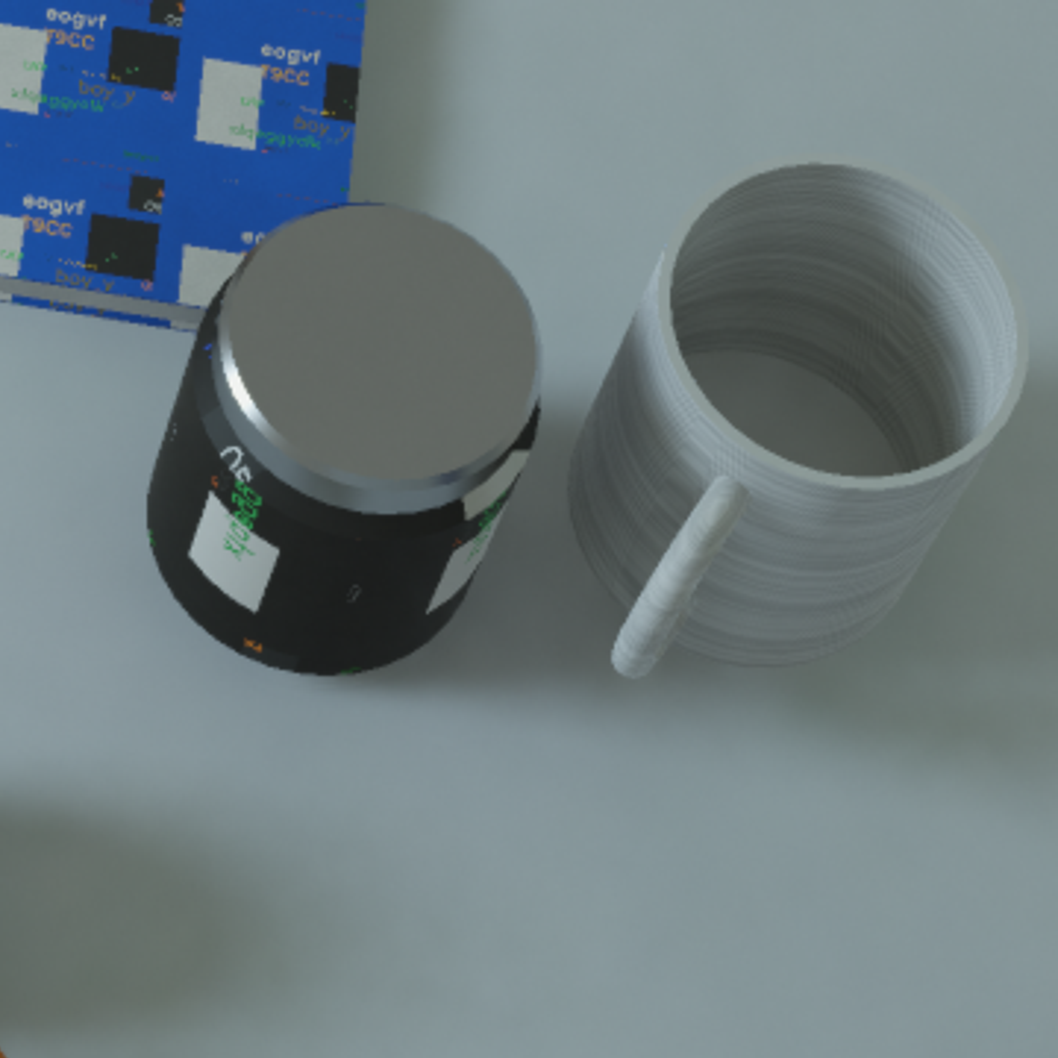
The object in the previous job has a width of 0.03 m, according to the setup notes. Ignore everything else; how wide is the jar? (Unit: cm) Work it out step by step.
Distance ≈ 125.9 cm
Edges: (183, 384), (509, 493)
Span in the image = sqrt((509 - 183)^2 + (493 - 384)^2) = 344 px
Focal length ≈ 5510 px
True span = distance * span in the image / focal length = 125.9 * 344 / 5510 = 7.9 cm
